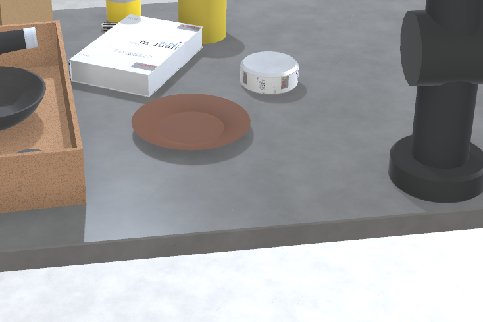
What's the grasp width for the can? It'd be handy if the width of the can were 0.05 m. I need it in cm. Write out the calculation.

Depth ≈ 140.5 cm
Edge pixels: (240, 73), (297, 73)
Apparent size = 297 - 240 = 57 px
Focal length ≈ 970 px
Real size = depth * apparent size / focal length = 140.5 * 57 / 970 = 8.3 cm
